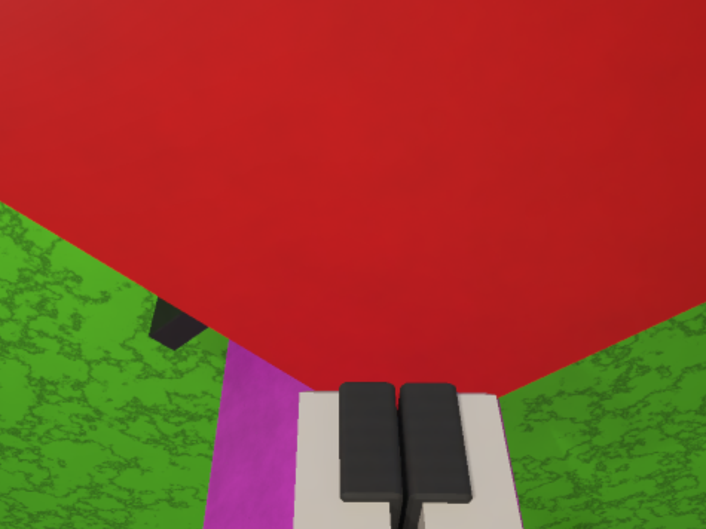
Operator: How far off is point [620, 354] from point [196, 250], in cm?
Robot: 179 cm
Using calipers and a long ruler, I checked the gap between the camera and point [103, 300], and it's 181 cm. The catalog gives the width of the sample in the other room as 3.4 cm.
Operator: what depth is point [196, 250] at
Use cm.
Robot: 45 cm
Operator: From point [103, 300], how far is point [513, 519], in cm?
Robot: 185 cm
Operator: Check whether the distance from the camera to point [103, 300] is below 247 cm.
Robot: yes
